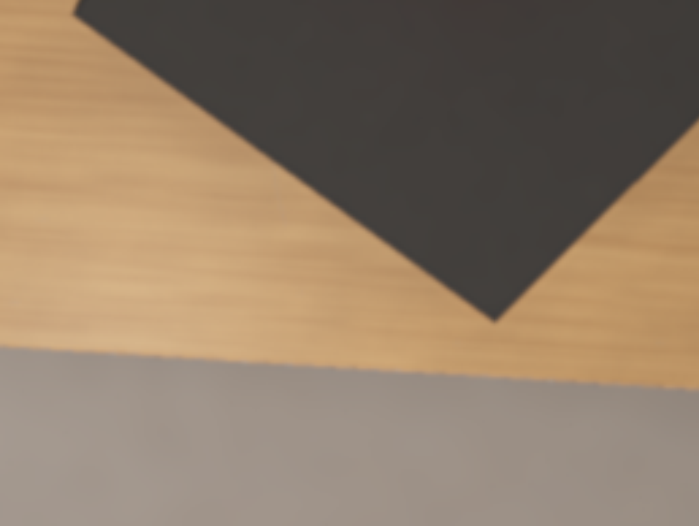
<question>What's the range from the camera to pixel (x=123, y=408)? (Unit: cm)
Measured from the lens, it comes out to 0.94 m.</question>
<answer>94</answer>
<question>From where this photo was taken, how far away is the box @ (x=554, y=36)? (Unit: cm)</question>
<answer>28.3</answer>
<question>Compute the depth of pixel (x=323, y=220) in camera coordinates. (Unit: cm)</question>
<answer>33.6</answer>
